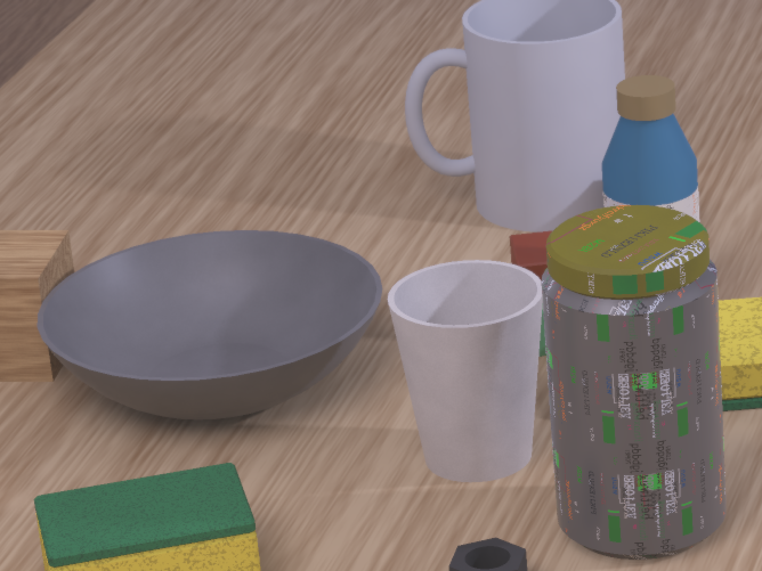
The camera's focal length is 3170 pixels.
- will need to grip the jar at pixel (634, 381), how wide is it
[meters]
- About 0.08 m.
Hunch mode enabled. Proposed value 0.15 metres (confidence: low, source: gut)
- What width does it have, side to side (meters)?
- About 0.08 m.
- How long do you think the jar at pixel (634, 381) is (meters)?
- About 0.16 m.
